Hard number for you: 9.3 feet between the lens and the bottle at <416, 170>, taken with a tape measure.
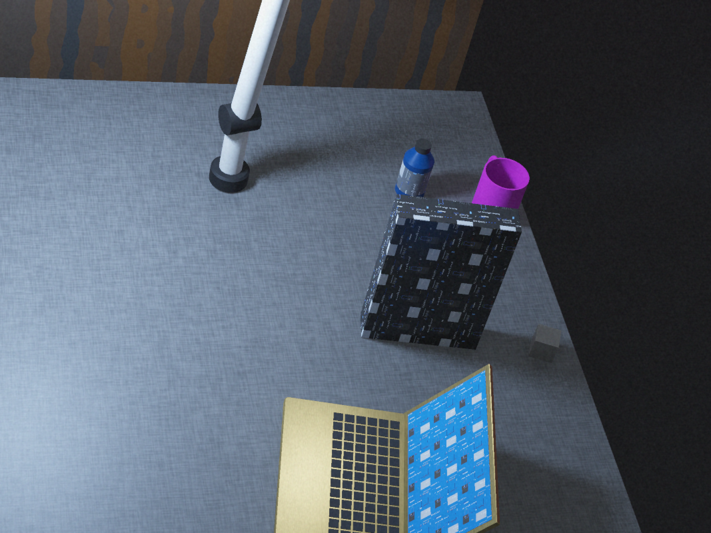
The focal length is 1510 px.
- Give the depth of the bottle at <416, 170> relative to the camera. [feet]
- 9.3 feet
